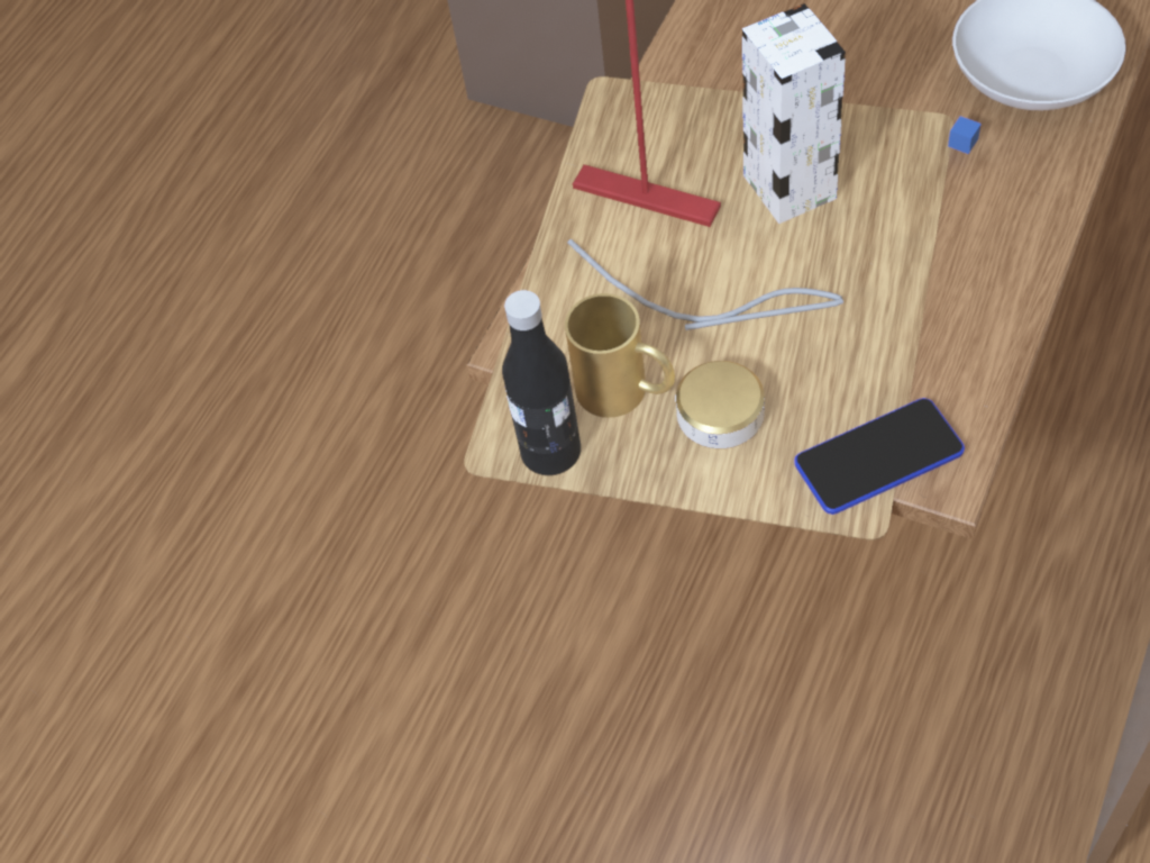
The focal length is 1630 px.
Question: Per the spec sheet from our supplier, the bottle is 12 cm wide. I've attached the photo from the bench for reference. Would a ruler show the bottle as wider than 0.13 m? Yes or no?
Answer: no

